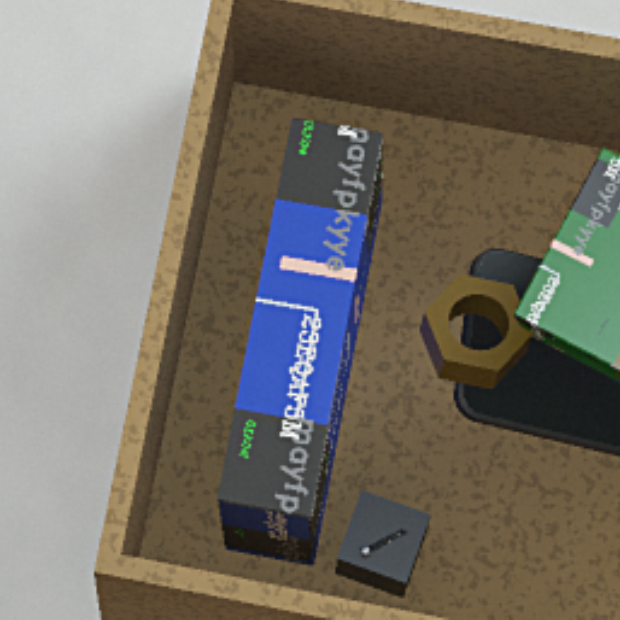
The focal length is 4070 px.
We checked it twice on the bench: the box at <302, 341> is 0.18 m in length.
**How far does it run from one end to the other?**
It's 0.18 m, as stated.

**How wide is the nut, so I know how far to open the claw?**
0.04 m

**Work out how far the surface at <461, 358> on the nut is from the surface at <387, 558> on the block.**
0.1 m

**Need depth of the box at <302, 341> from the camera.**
Depth: 1.63 m.

